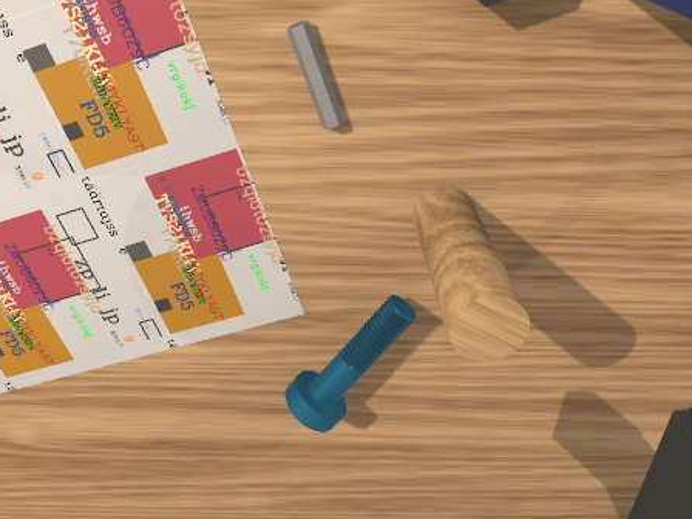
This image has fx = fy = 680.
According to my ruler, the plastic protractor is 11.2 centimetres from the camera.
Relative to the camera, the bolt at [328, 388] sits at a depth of 32.8 centimetres.
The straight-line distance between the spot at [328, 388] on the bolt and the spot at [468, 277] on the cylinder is 11.5 centimetres.
